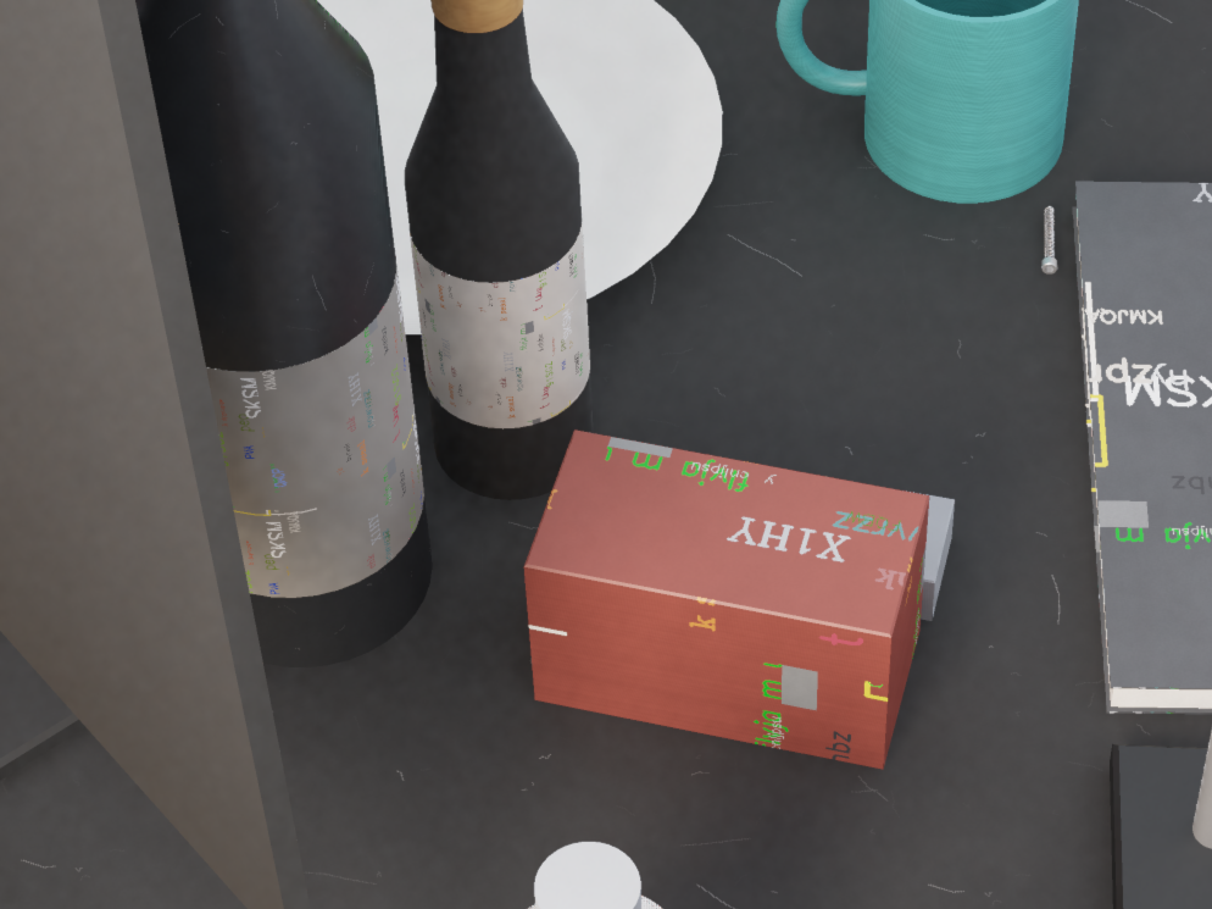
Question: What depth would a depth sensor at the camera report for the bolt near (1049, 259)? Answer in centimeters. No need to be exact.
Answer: 124 centimetres

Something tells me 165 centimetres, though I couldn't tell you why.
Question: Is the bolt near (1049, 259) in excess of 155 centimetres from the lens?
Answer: no

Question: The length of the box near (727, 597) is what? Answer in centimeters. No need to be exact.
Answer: 14 centimetres

